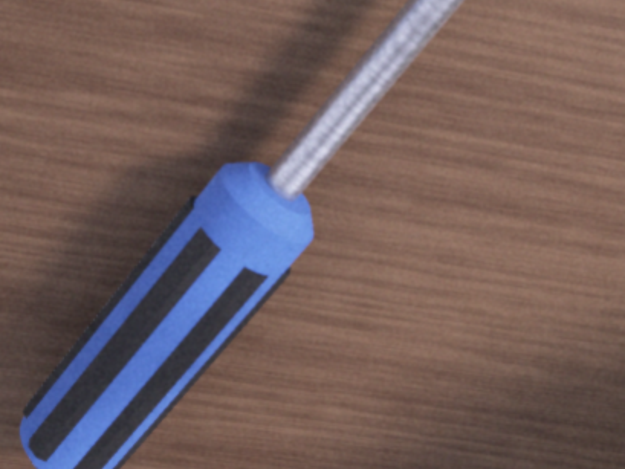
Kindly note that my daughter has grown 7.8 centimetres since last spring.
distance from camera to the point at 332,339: 16.2 centimetres.
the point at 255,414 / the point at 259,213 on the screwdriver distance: 5.3 centimetres.
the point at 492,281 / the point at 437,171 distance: 2.4 centimetres.
